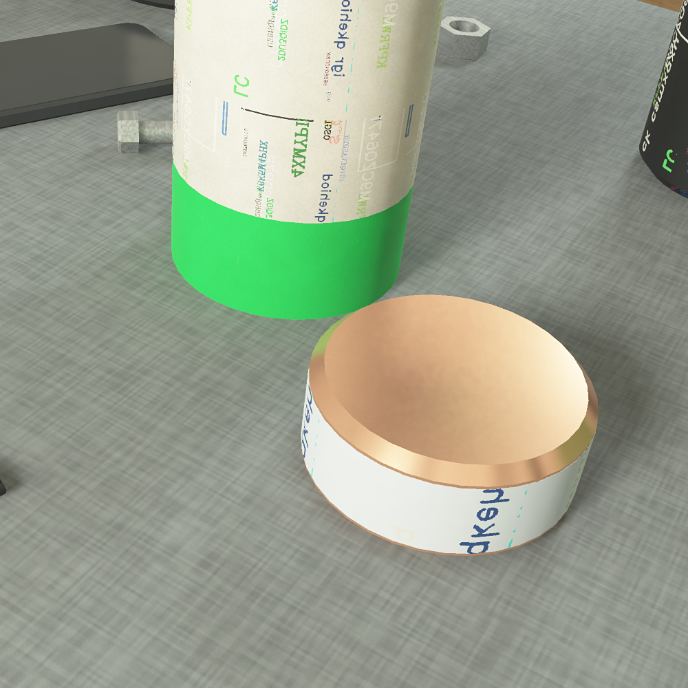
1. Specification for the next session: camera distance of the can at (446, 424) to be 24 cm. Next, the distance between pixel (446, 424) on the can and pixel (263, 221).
10.6 cm
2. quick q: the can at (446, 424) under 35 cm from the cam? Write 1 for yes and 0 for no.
1
